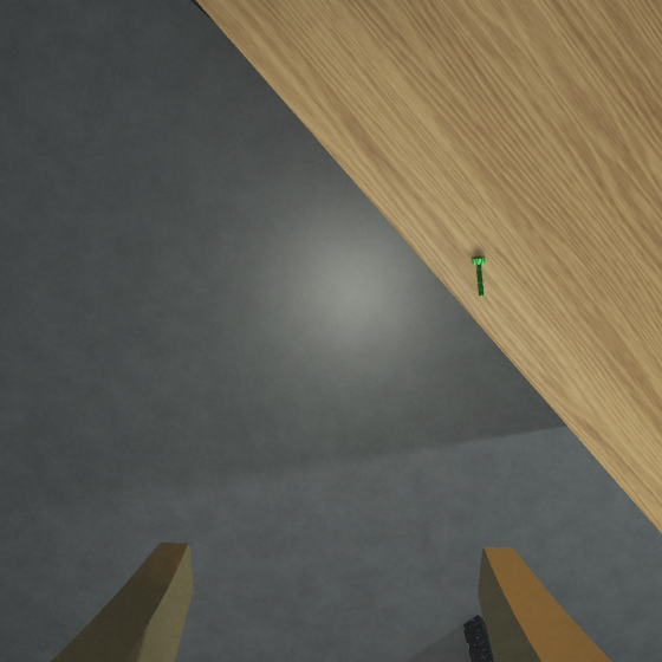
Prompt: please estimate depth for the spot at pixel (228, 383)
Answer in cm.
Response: 121 centimeters

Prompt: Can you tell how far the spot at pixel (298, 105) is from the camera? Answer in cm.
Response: 37.5 centimeters

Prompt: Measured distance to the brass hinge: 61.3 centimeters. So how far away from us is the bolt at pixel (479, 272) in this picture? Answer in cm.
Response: 40.5 centimeters

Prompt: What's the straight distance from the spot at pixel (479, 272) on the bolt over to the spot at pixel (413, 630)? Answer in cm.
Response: 129.5 centimeters

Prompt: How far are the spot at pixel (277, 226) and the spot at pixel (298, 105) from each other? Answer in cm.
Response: 73.2 centimeters

